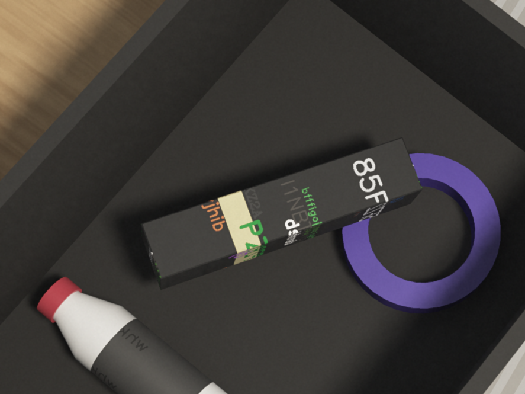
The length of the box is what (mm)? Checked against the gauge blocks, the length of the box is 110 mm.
110 mm
